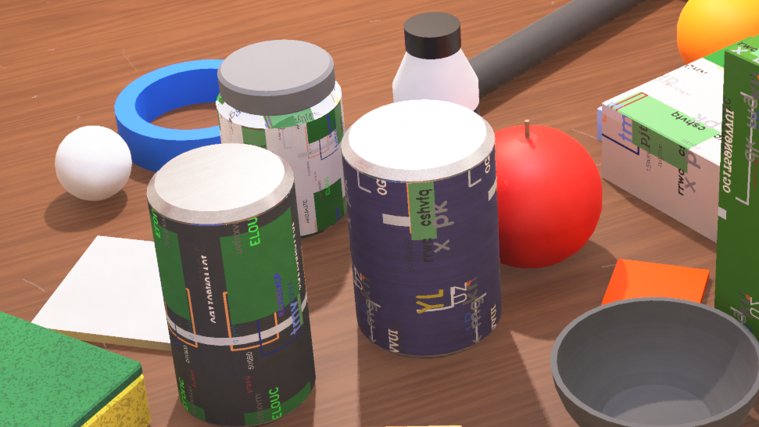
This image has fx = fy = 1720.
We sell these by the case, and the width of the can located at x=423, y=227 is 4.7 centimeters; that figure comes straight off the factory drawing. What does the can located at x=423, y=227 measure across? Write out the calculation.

True size = 4.7 cm (your figure)
There's nothing to calculate: the width is 4.7 cm.
